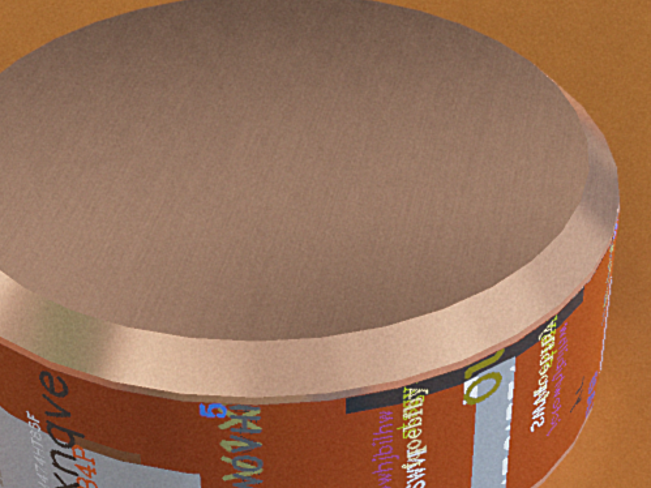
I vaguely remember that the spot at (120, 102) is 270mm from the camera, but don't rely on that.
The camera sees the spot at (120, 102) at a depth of 203mm.
